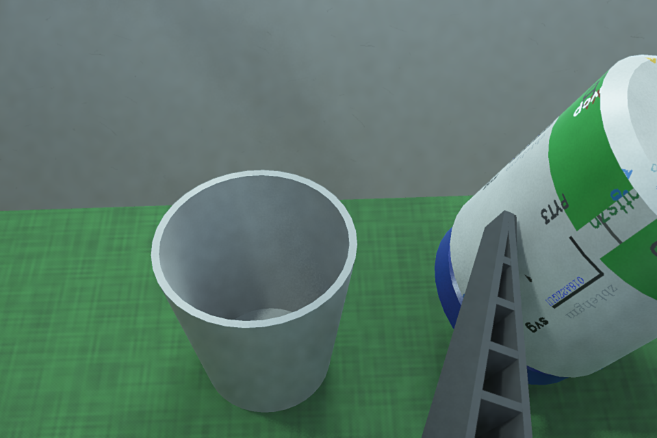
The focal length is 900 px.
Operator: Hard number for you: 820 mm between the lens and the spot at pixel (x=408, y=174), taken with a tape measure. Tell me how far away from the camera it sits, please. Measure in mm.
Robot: 820 mm
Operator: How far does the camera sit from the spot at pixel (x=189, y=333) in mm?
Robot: 352 mm
